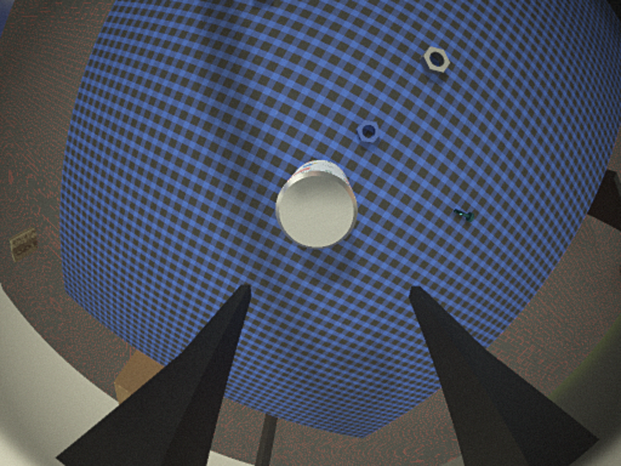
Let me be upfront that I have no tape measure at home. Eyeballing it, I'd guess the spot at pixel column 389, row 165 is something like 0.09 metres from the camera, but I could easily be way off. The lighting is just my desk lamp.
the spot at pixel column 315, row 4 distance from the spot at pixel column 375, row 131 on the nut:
0.19 metres
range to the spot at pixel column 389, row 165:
0.31 metres
